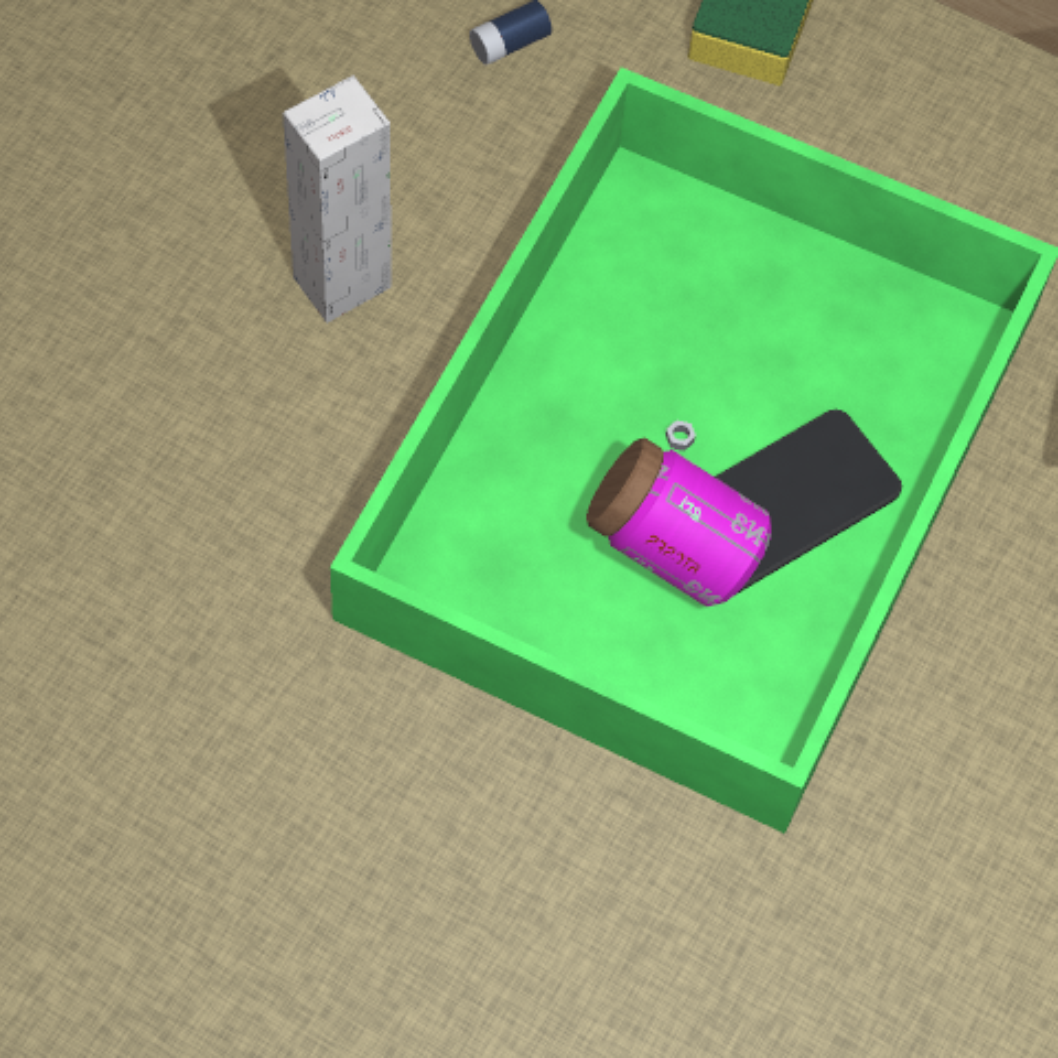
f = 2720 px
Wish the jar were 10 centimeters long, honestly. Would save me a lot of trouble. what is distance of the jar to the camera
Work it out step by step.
Actual span: about 10.2 cm
Opposite edges: (607, 476), (754, 570)
Span in the image = sqrt((754 - 607)^2 + (570 - 476)^2) = 174 px
Depth = focal length * actual span / span in the image = 2720 * 10.2 / 174 = 159.4 cm
